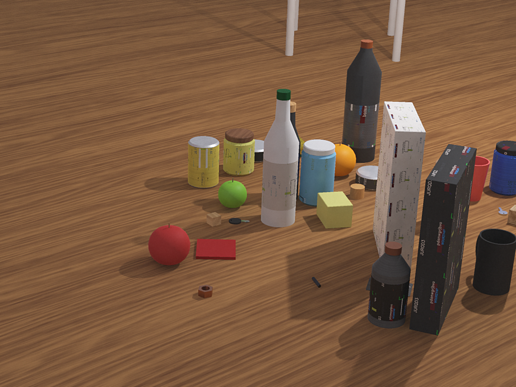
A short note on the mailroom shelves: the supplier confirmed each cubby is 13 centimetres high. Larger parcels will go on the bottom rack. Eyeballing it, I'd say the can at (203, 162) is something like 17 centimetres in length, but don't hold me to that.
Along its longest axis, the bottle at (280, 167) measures 31 centimetres.
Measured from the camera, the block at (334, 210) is 211 centimetres away.
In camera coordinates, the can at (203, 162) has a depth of 228 centimetres.
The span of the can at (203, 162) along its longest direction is 12 centimetres.
